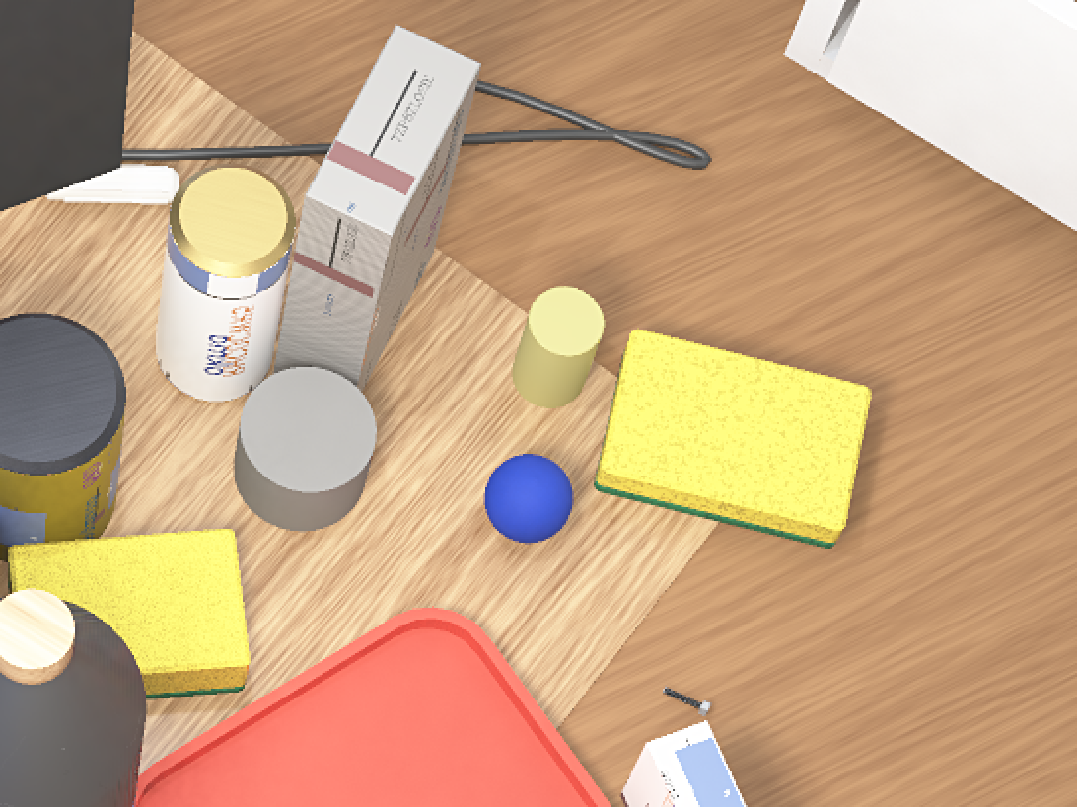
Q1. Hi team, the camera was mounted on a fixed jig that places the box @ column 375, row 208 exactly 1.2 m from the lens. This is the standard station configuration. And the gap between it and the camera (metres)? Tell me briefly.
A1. It's 1.2 m, as stated.

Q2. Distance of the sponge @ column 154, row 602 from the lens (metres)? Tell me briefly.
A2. 1.27 m from the camera.

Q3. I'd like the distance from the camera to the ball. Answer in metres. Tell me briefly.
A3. It's 1.29 m away.

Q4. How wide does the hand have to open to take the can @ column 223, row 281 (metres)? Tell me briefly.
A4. 0.04 m

